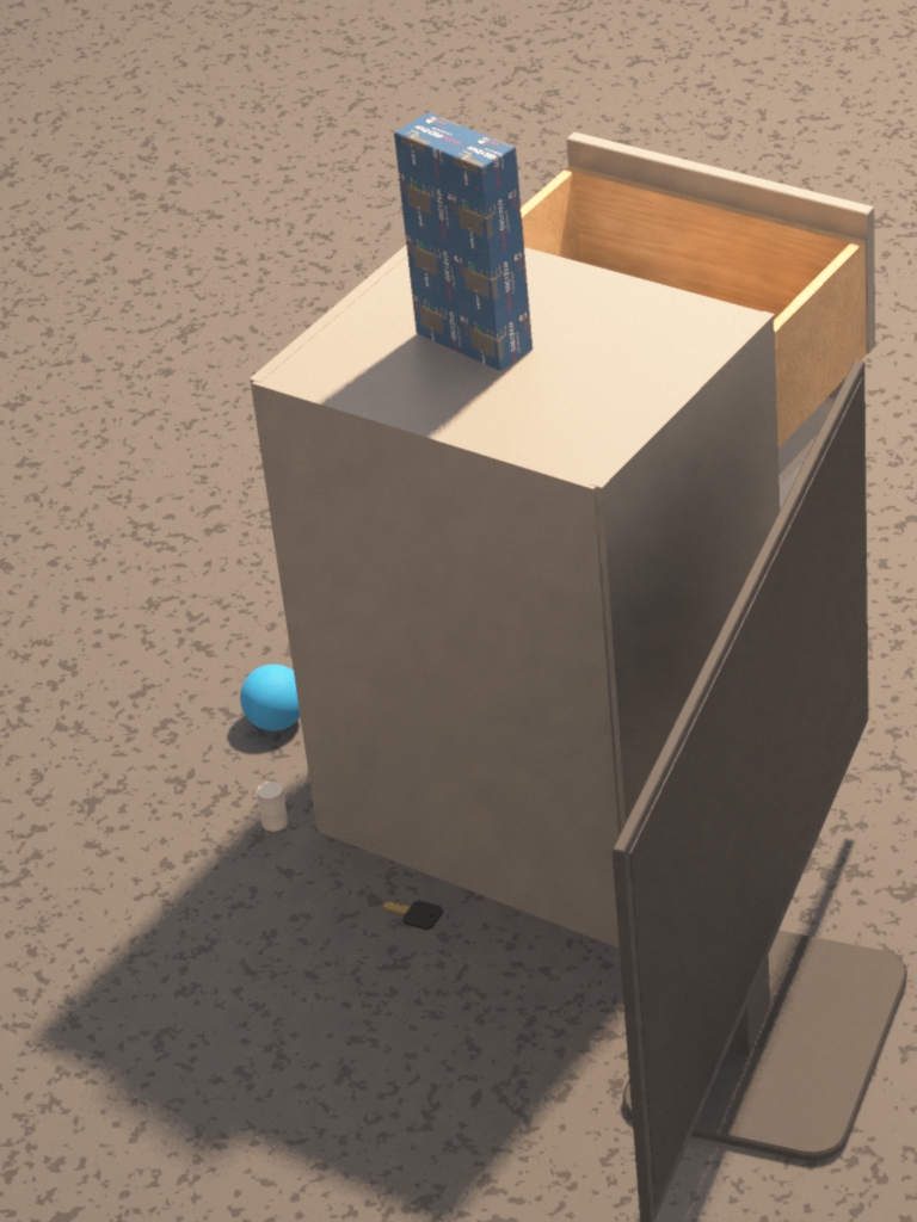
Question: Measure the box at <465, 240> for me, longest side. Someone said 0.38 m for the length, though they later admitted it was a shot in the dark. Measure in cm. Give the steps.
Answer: Distance from the camera ≈ 238.4 cm
Edge pixels: (452, 122), (479, 360)
Size in pixels = √((479 - 452)² + (360 - 122)²) = 240 px
Focal length ≈ 3270 px
True size = distance from the camera · size in pixels / focal length = 238.4 · 240 / 3270 = 17.5 cm
